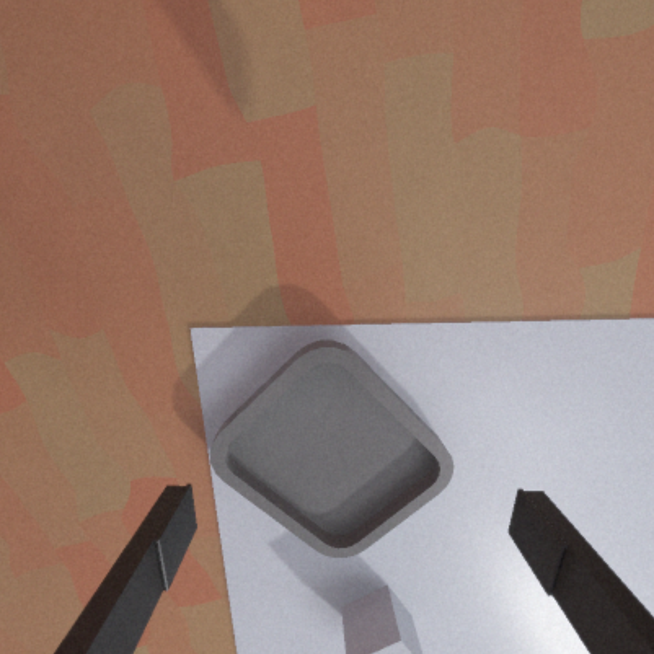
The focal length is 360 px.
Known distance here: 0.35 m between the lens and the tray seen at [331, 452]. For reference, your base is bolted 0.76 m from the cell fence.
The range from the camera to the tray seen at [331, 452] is 0.35 m.
